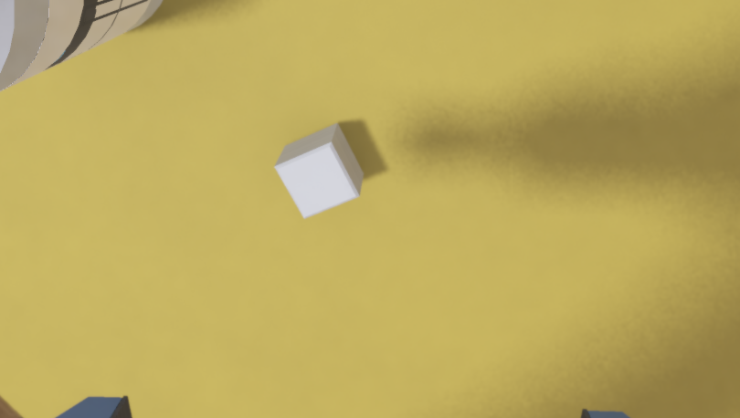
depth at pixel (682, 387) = 11.7 inches
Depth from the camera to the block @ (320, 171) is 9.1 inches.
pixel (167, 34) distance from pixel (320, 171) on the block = 3.1 inches
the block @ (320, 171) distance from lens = 9.1 inches
